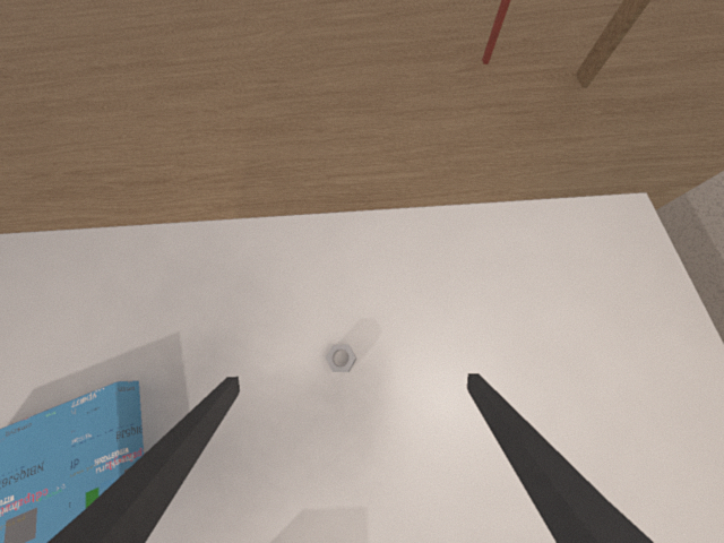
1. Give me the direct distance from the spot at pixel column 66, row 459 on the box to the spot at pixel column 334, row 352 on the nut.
0.246 m.
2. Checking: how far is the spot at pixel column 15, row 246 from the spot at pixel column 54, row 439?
0.282 m.
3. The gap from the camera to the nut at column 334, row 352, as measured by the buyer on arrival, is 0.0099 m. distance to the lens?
I think there's been a mix-up: it looks like 0.256 m, not 0.0099 m.
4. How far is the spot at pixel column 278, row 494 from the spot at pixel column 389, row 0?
2.875 m.
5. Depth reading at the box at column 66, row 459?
0.226 m.
